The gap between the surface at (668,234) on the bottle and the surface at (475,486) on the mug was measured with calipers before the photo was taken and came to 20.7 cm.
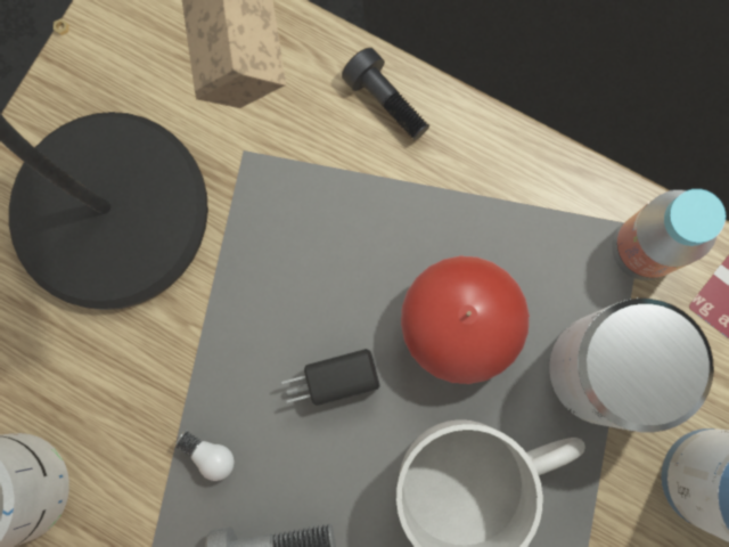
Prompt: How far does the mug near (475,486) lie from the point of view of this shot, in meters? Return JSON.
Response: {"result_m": 0.569}

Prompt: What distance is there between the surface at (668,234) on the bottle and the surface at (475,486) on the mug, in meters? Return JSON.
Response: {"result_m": 0.207}

